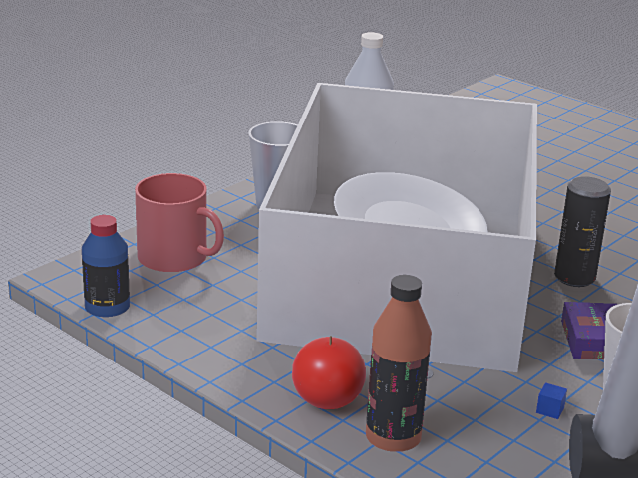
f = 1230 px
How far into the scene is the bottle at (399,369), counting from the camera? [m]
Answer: 1.2
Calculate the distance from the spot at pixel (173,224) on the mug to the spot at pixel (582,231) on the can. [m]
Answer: 0.51
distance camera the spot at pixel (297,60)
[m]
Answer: 4.18
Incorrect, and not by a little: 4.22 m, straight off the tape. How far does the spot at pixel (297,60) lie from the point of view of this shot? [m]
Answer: 4.22
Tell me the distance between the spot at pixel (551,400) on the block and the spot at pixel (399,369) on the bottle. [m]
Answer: 0.2
